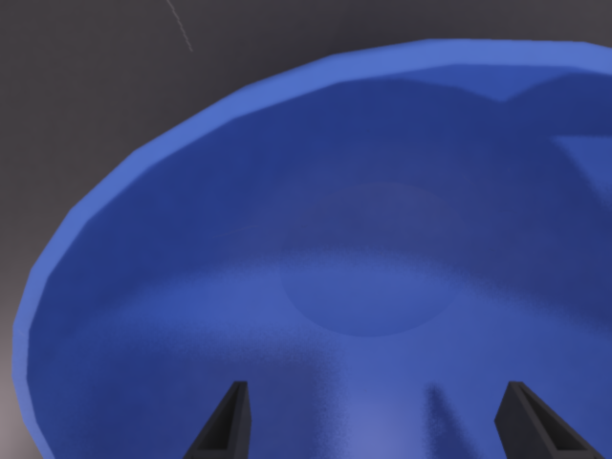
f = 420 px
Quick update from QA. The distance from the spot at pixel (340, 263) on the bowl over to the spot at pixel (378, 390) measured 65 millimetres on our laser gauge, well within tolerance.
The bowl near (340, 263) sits 164 millimetres from the camera.
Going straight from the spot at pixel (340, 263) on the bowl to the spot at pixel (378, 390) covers 65 millimetres.
